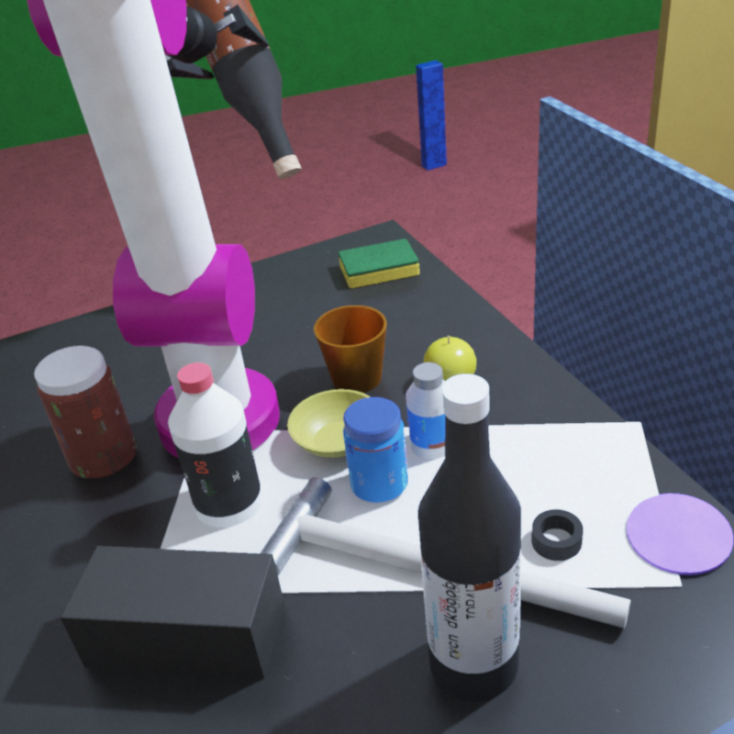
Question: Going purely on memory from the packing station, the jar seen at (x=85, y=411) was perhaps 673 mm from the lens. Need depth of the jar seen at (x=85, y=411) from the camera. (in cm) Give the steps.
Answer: Actual size ≈ 14.2 cm
Edges: (63, 348), (107, 475)
Size in the image = √((107 - 63)² + (475 - 348)²) = 134 px
Focal length ≈ 880 px
Distance from the camera = focal length · actual size / size in the image = 880 · 14.2 / 134 = 93.3 cm
